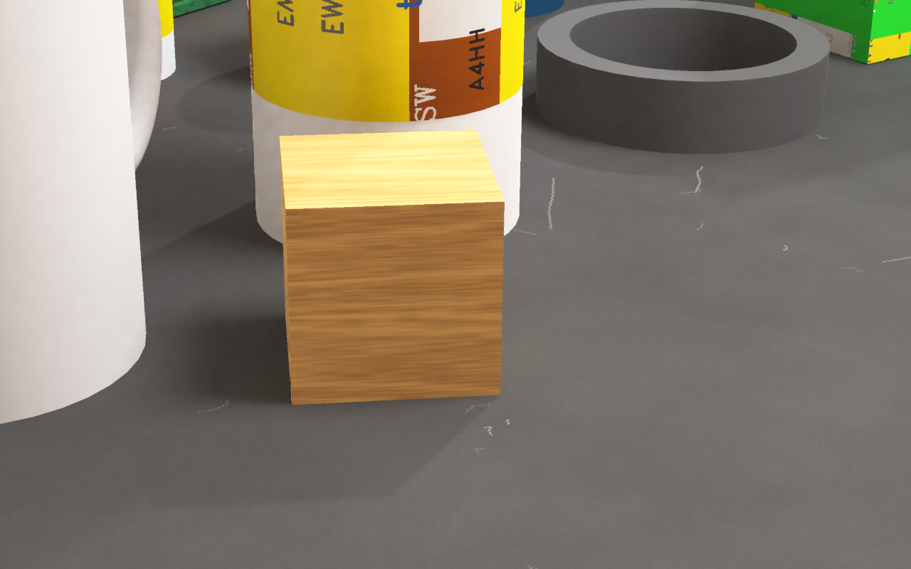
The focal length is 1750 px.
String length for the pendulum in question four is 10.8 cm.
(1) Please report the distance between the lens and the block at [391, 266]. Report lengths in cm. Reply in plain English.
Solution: The depth is 38.7 cm.
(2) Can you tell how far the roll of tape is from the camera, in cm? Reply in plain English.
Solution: Roughly 54.6 cm from the viewpoint.
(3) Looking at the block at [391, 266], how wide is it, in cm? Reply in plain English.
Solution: Around 4.8 cm, I'd say.
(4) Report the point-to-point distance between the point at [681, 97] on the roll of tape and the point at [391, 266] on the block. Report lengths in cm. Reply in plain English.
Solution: 18.8 cm or so.
